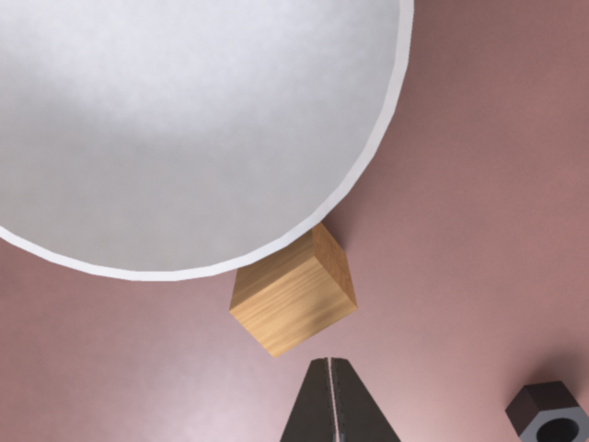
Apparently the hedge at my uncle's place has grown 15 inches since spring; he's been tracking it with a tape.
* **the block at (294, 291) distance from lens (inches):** 5.1
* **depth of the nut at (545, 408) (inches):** 6.9
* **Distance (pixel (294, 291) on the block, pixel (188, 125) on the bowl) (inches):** 2.3
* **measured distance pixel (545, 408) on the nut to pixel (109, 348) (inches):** 6.6
